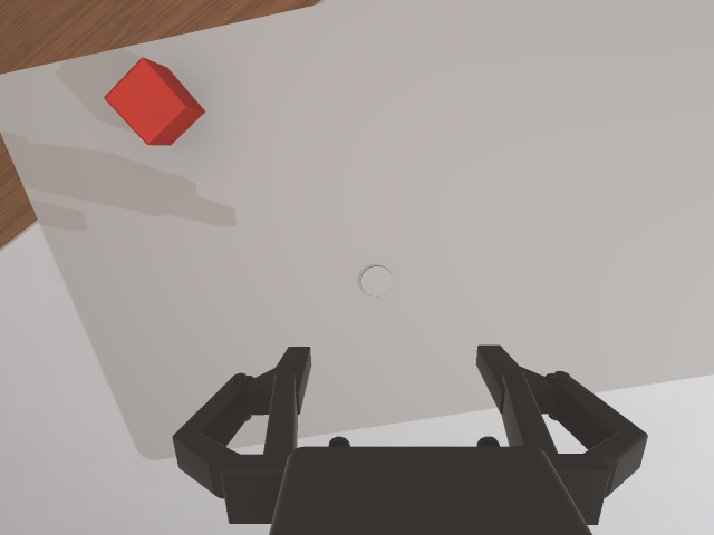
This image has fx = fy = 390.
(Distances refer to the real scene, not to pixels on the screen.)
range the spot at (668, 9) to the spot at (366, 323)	243 mm
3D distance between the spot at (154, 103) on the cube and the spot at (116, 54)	51 mm
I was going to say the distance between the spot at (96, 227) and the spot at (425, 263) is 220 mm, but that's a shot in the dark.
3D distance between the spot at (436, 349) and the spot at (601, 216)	133 mm
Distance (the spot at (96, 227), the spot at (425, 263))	208 mm
